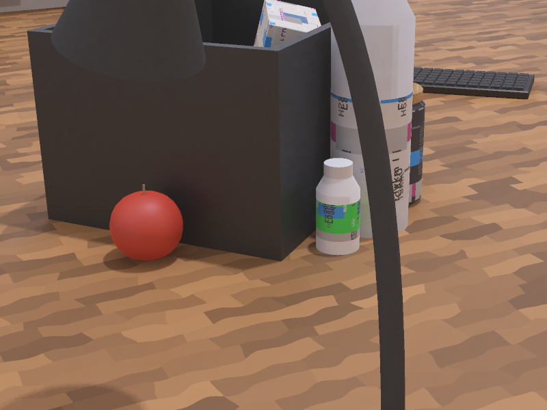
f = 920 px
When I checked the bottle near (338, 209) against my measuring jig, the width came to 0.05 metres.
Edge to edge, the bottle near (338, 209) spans 0.05 metres.
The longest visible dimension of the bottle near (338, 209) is 0.11 metres.
